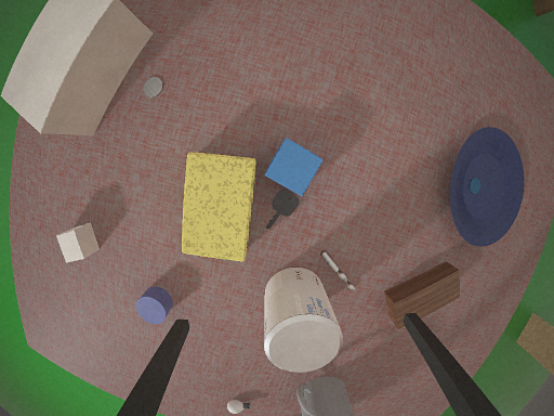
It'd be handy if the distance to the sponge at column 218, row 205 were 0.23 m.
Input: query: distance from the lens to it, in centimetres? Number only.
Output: 26
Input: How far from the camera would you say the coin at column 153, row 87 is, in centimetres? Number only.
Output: 26.8
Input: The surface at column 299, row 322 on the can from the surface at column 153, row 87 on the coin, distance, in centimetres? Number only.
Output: 29.7
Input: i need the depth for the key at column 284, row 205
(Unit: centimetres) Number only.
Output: 30.1
